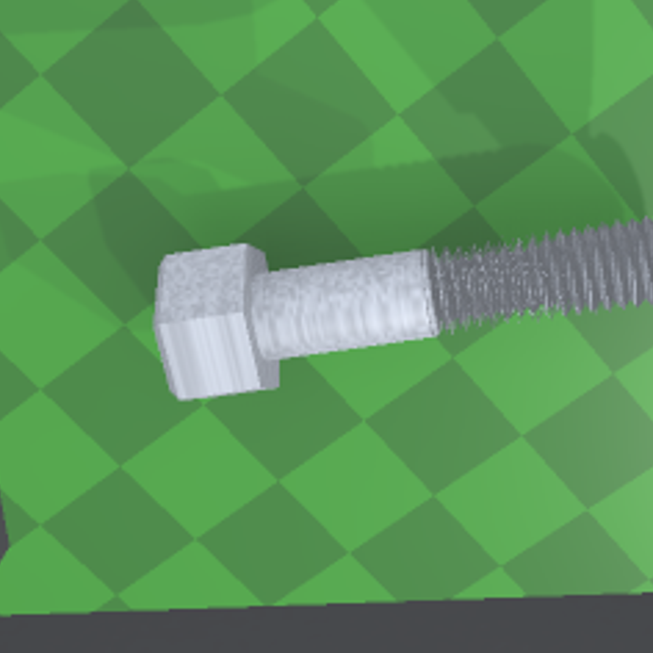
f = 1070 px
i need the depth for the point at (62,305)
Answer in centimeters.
15.9
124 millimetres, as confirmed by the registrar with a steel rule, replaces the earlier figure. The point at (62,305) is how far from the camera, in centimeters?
12.4
